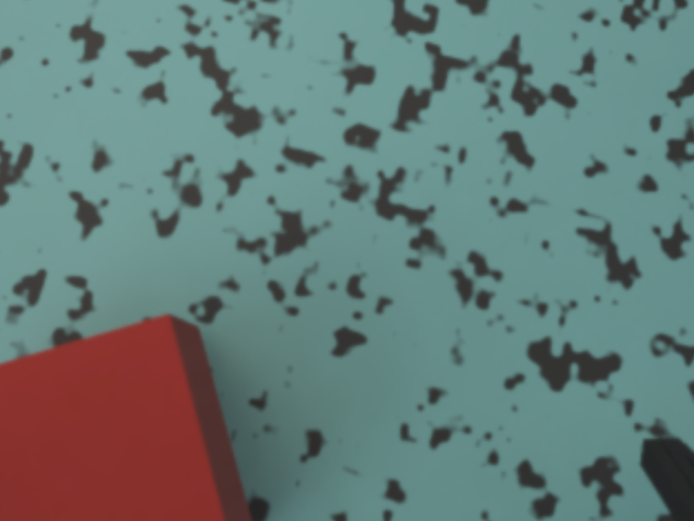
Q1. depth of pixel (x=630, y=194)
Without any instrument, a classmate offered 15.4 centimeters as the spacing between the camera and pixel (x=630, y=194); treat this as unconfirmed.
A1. 13.7 centimeters

